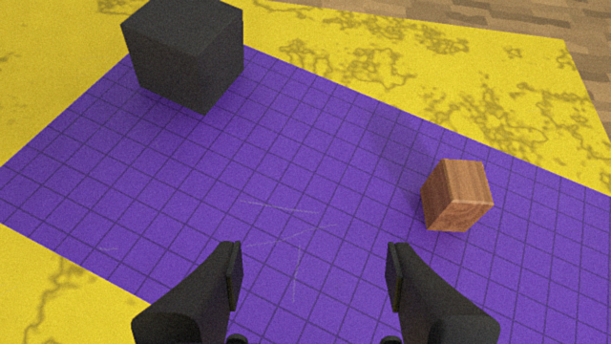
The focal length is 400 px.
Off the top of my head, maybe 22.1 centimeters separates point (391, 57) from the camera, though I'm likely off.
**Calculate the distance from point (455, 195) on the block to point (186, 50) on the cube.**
17.9 centimeters

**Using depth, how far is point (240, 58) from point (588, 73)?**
154.9 centimeters

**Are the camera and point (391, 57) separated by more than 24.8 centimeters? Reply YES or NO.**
YES

